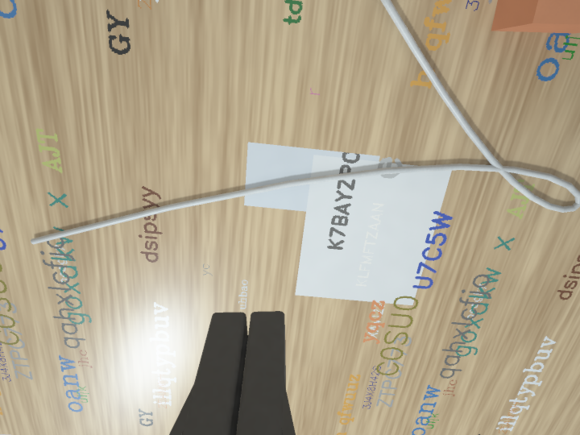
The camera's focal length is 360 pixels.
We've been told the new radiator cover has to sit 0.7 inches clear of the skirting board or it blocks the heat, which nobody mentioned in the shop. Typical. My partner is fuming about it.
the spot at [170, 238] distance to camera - 7.3 inches
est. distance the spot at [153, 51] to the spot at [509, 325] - 9.3 inches
